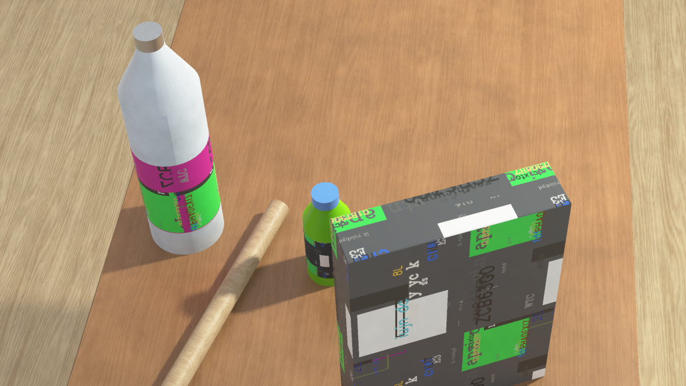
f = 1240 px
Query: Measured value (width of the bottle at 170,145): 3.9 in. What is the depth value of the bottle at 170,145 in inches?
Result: 60 in
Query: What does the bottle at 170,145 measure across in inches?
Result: 3.9 in
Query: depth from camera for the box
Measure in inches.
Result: 52.4 in
